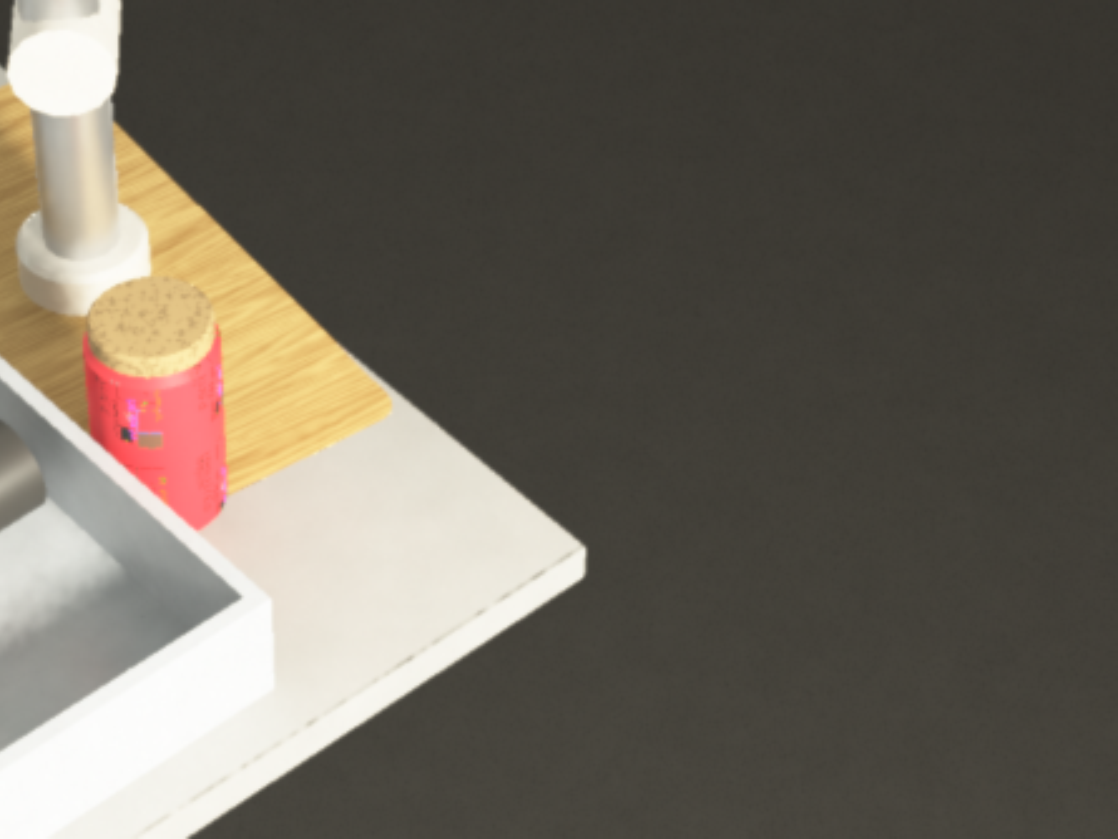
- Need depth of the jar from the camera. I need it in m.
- 1.61 metres, roughly.
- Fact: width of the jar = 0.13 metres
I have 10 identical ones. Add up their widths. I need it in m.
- Going by the figure you gave, it's 1.3 metres.
